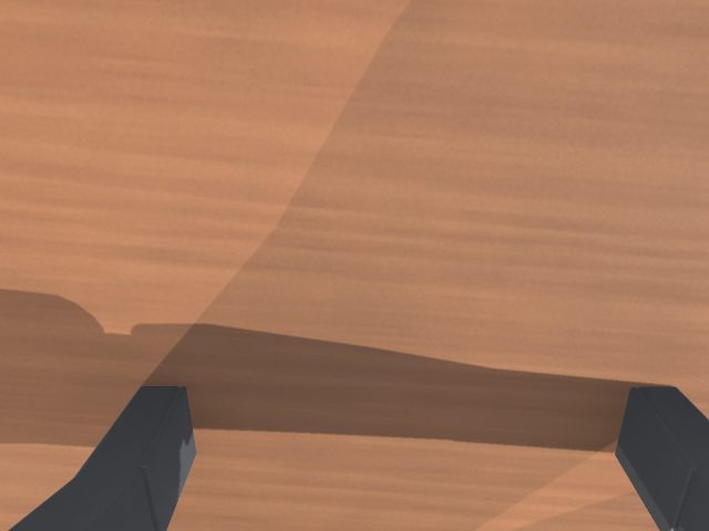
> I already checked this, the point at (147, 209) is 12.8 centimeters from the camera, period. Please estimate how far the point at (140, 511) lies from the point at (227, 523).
5.4 centimeters
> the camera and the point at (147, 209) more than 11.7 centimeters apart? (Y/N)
Y
